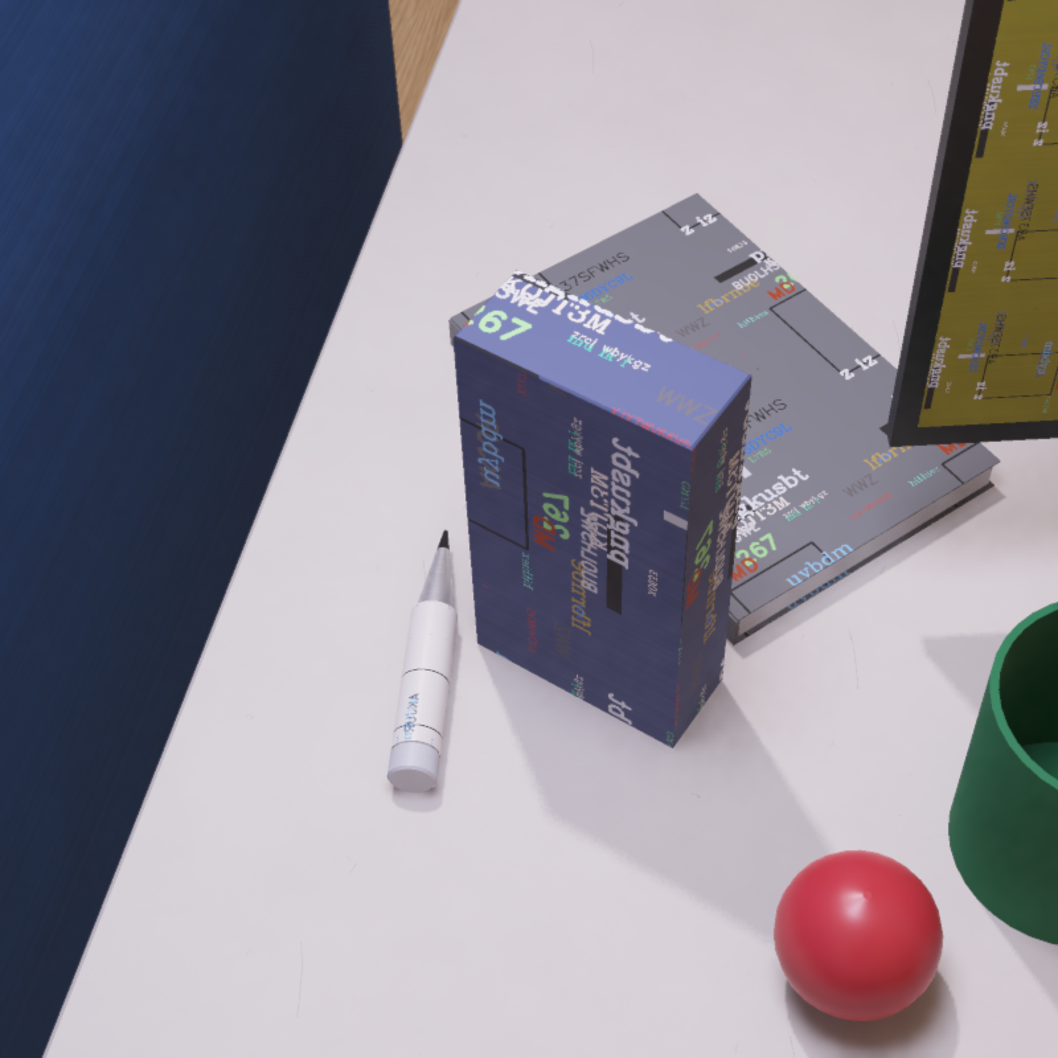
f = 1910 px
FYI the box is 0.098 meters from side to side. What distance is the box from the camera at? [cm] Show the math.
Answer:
Actual span = 9.8 cm (given)
Opposite edges: (466, 496), (736, 522)
Span in pixels = √((736 − 466)² + (522 − 496)²) = 271 px
Depth = focal length × actual span ÷ span in pixels = 1910 × 9.8 ÷ 271 = 69.1 cm
